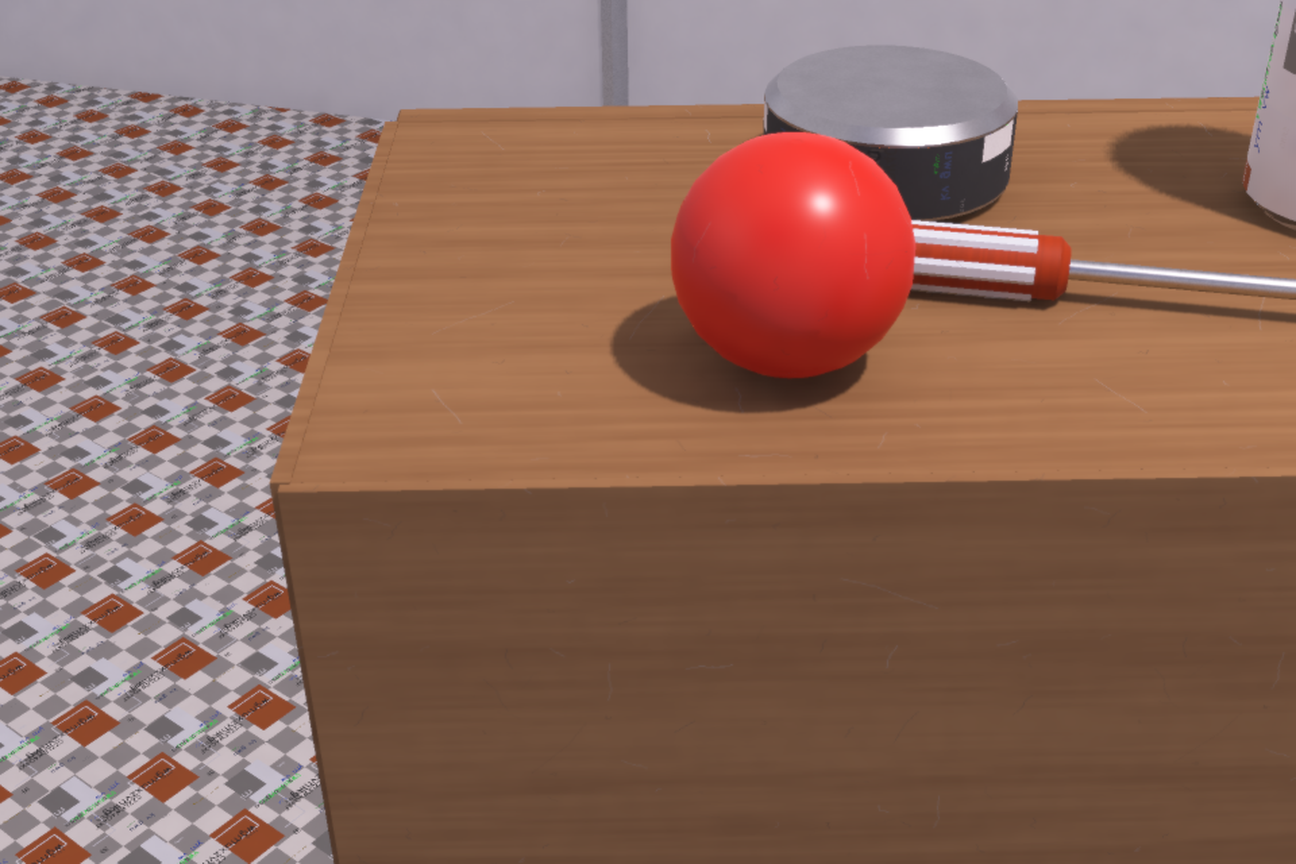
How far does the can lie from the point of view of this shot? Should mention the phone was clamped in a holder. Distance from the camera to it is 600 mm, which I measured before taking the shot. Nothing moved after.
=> 600 mm
